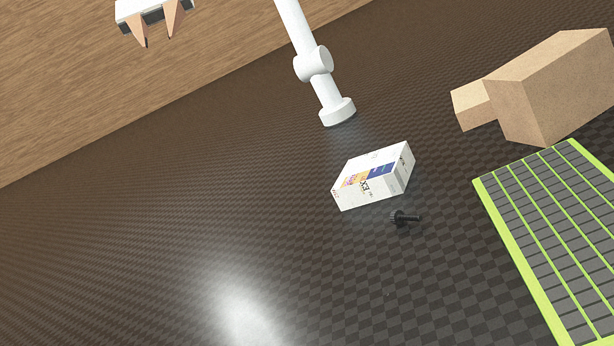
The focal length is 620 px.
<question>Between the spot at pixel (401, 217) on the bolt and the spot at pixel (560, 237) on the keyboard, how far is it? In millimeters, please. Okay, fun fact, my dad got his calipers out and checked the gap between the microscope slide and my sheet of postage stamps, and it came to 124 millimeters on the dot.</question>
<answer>Close to 234 millimeters.</answer>
